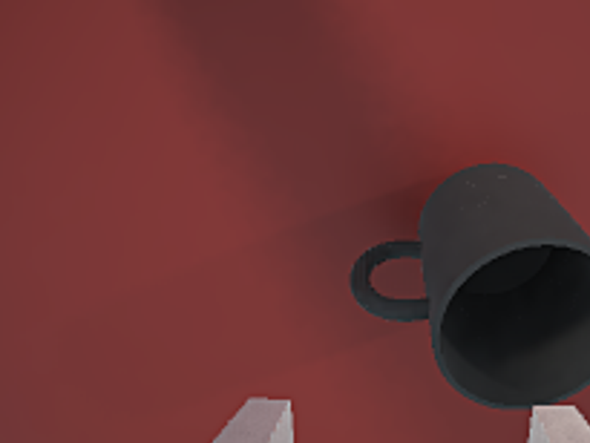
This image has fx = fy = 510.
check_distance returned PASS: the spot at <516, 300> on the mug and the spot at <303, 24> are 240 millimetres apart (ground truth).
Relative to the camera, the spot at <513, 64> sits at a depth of 297 millimetres.
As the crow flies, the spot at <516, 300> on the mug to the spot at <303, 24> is 240 millimetres.
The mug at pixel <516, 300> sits 332 millimetres from the camera.
